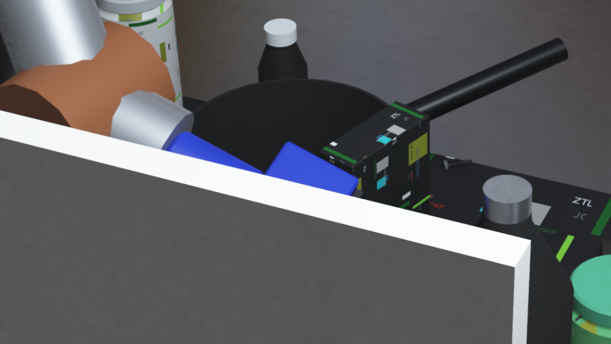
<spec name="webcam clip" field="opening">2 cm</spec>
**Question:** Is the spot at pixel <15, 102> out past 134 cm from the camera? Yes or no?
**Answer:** no

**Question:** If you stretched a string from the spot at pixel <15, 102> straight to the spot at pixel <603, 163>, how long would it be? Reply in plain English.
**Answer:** About 216 cm.

